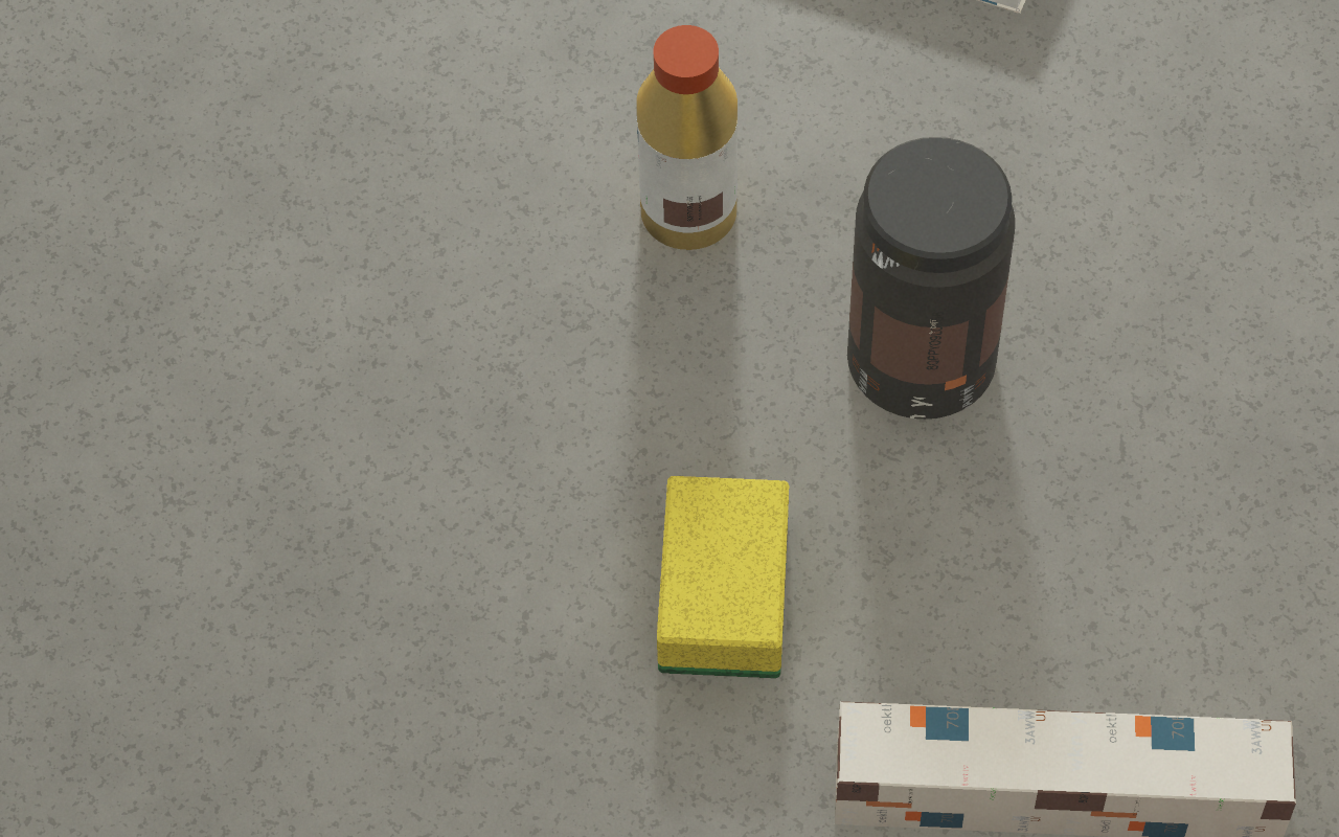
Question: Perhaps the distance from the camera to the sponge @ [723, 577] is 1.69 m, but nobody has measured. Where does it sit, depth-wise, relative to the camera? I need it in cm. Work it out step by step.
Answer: Physical span: about 9.1 cm
Edge pixels: (717, 675), (727, 478)
Span in the image = sqrt((727 - 717)^2 + (675 - 478)^2) = 197 px
Focal length: about 3180 px
Depth = focal length * physical span / span in the image = 3180 * 9.1 / 197 = 146.9 cm
